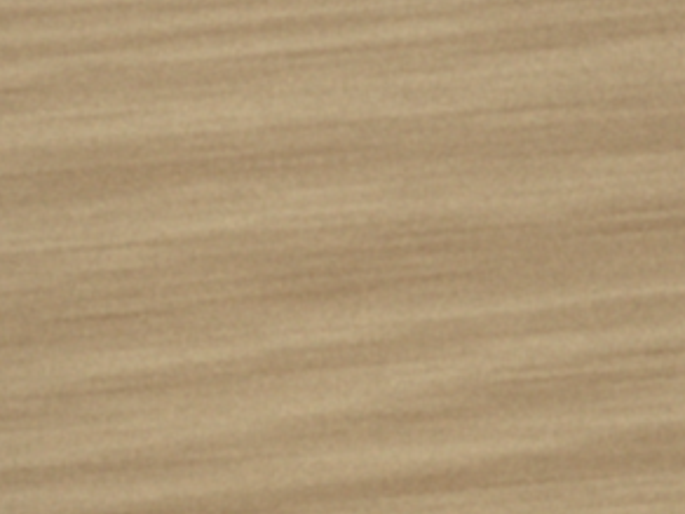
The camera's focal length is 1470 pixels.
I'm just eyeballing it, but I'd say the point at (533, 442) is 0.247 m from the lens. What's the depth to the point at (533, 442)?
Approx. 0.244 m.
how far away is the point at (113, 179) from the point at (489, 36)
Approx. 0.062 m.
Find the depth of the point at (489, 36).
Approx. 0.233 m.
